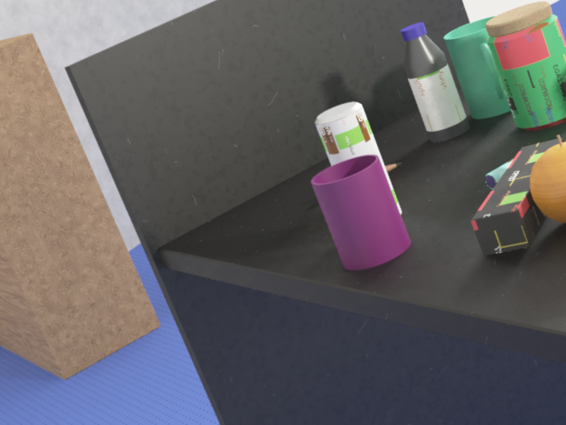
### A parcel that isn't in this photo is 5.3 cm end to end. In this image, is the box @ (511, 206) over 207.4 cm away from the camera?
no

